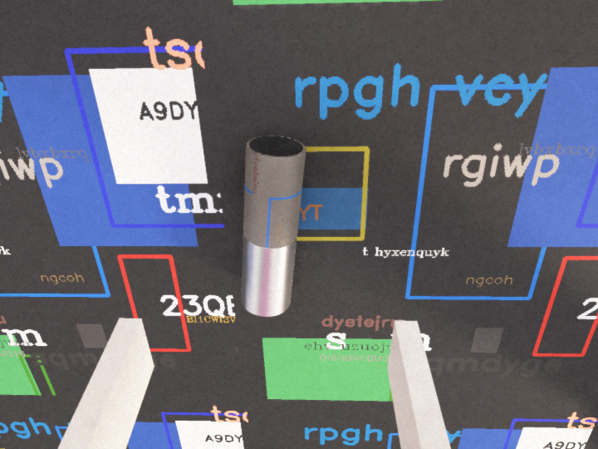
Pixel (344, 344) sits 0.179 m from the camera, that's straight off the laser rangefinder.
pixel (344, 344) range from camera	0.179 m
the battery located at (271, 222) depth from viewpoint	0.133 m
